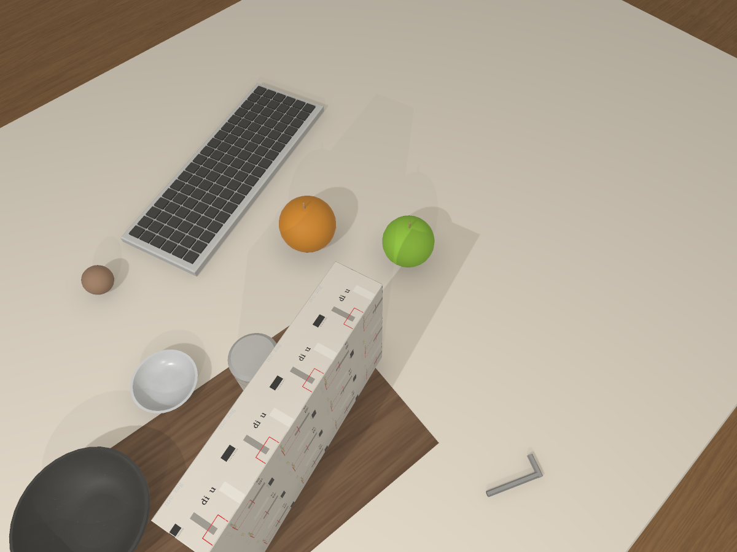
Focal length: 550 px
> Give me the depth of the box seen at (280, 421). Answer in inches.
18.4 in
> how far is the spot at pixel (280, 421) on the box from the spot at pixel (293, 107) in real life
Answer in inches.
23.5 in
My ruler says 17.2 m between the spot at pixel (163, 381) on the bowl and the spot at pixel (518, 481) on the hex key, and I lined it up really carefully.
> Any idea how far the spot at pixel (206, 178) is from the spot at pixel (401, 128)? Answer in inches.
12.6 in
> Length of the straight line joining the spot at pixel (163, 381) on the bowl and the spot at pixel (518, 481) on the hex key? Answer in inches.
Roughly 17.2 in. The 17.2 m figure must have the wrong number or unit.
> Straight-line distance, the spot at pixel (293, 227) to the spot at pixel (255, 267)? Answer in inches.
3.5 in
